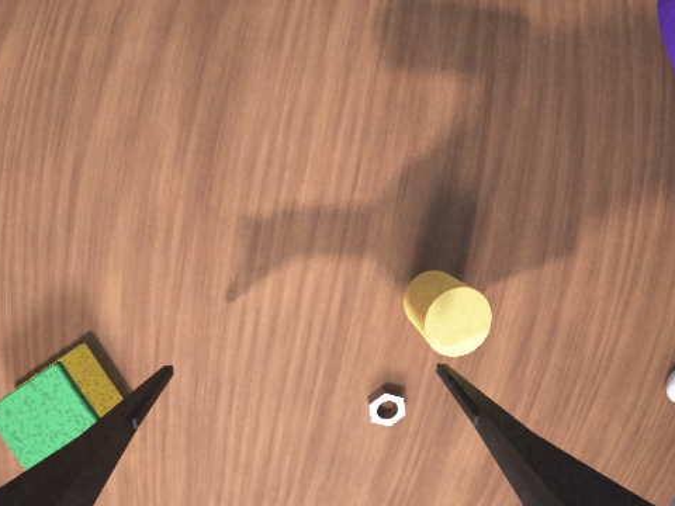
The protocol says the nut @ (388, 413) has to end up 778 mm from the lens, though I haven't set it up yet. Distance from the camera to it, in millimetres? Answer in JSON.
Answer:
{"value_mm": 222}
